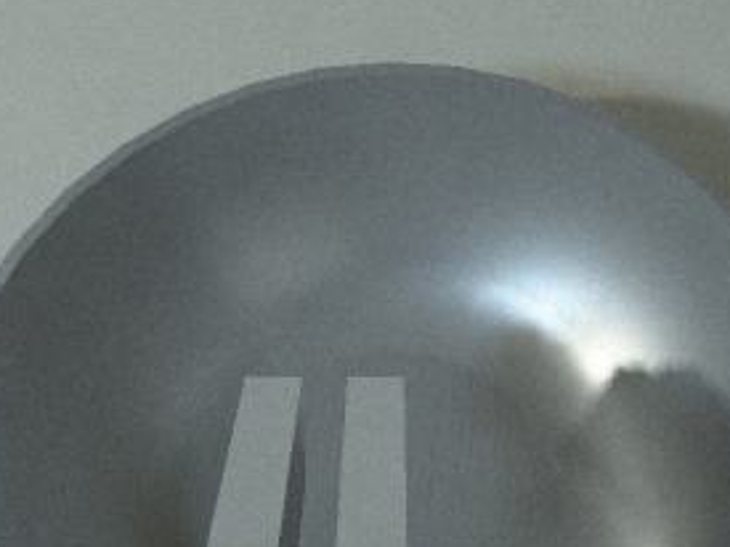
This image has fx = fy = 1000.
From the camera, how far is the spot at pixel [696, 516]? around 204 mm
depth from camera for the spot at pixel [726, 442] around 203 mm
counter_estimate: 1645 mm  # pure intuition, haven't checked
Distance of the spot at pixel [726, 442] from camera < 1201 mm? yes
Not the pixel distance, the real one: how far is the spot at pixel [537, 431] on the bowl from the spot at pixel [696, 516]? around 39 mm
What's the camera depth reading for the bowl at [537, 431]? around 226 mm
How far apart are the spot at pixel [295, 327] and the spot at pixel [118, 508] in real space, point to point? around 56 mm
